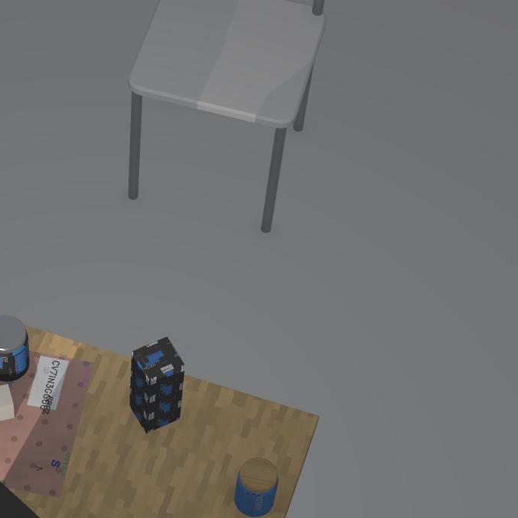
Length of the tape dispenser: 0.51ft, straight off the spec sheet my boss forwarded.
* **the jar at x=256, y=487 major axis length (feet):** 0.4
